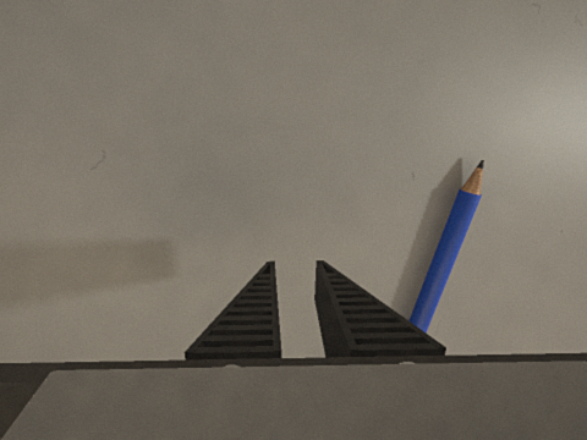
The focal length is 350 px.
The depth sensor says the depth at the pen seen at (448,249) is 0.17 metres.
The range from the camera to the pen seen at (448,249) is 0.17 metres.
